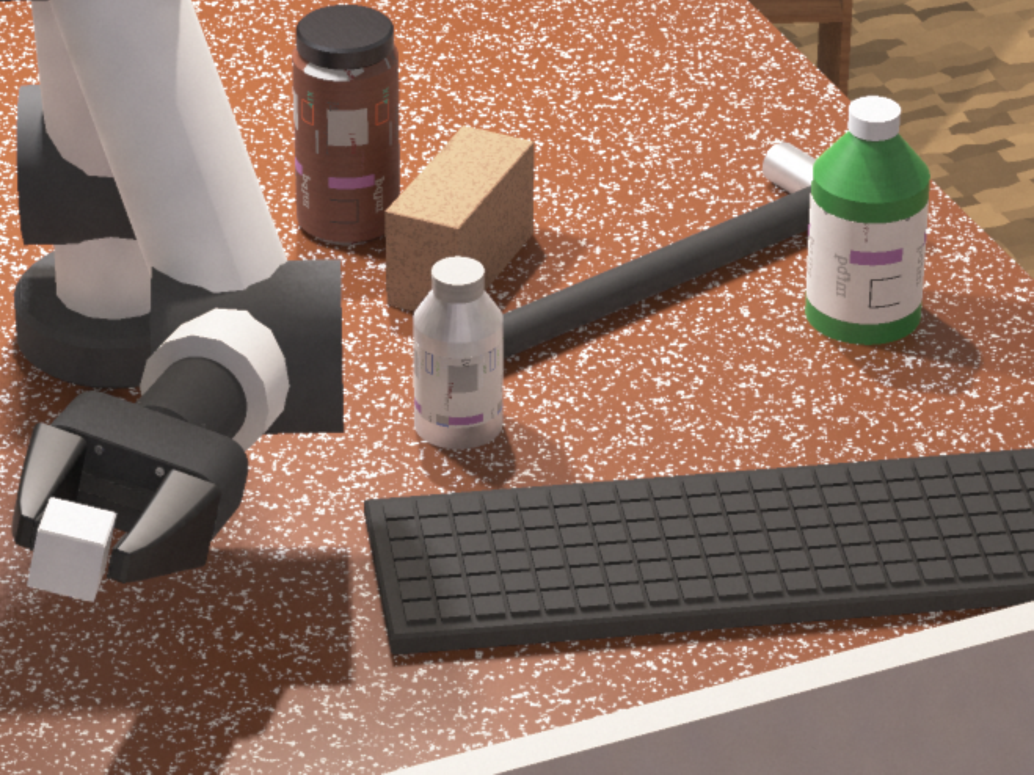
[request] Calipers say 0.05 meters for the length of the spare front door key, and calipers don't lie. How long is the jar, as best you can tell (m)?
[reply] 0.15
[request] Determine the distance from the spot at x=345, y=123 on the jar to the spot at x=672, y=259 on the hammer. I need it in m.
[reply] 0.22
